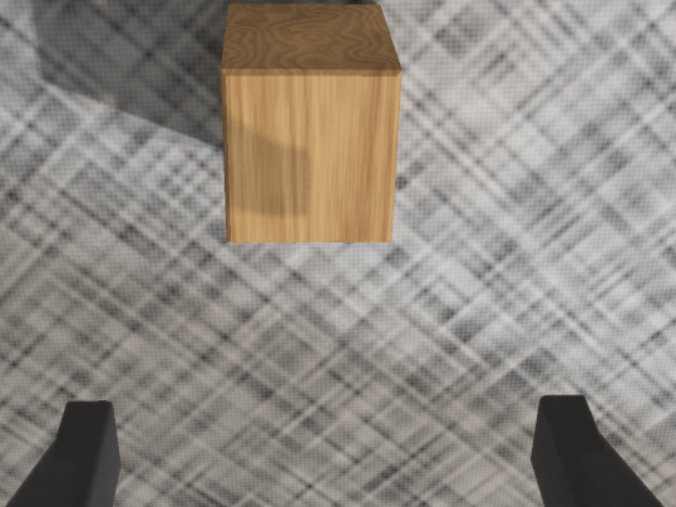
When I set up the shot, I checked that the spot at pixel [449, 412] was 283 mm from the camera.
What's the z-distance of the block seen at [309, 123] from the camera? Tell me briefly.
The z-distance from the camera to the block seen at [309, 123] is 188 mm.
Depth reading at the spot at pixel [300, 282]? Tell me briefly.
The z-distance from the camera to the spot at pixel [300, 282] is 258 mm.
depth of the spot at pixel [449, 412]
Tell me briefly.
The spot at pixel [449, 412] sits 283 mm from the camera.
